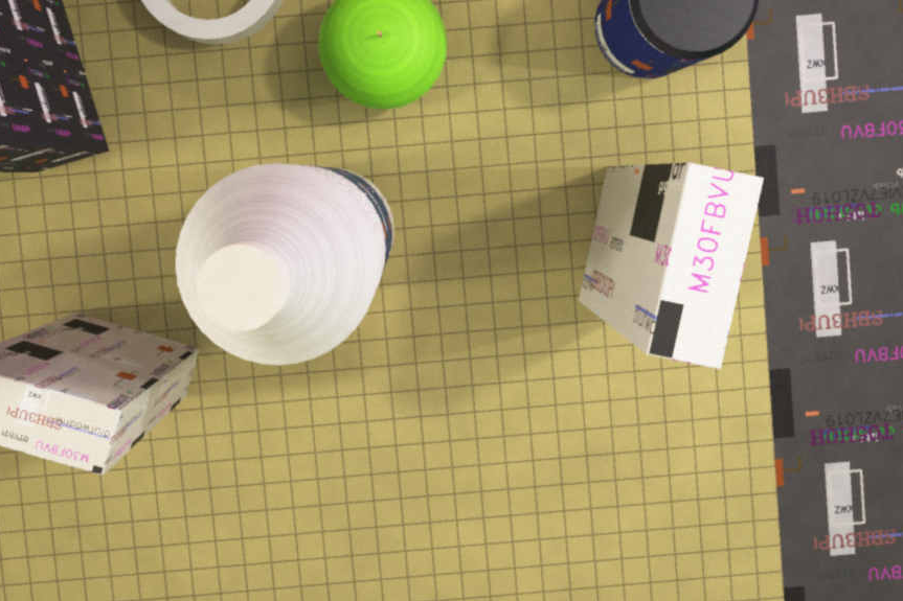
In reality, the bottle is 8.7 cm wide.
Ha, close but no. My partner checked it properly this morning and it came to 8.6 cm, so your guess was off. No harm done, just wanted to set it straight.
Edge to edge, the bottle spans 8.6 cm.
